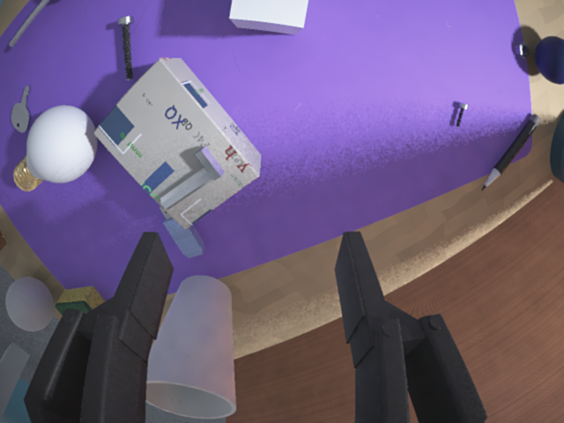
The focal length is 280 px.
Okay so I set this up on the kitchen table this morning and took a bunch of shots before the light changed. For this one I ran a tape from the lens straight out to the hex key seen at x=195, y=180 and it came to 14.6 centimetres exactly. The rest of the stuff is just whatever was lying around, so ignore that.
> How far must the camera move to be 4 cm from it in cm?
That comes to 10.6 cm.
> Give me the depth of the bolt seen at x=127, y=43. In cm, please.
That's 13.6 cm.
